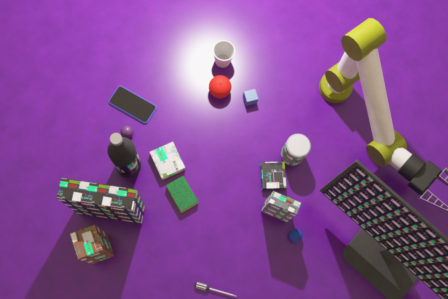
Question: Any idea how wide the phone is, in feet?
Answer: 0.2 feet

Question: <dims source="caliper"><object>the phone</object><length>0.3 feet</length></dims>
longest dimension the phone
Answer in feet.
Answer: 0.3 feet

